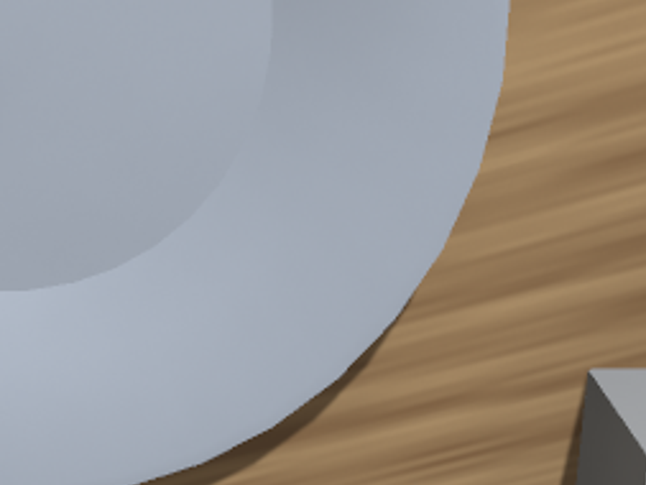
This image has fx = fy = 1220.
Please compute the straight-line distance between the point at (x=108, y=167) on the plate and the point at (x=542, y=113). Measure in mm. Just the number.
82
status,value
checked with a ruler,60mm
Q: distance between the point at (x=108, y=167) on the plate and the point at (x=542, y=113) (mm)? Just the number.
60
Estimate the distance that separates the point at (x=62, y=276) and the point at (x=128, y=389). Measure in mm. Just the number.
19
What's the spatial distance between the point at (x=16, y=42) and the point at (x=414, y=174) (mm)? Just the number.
55
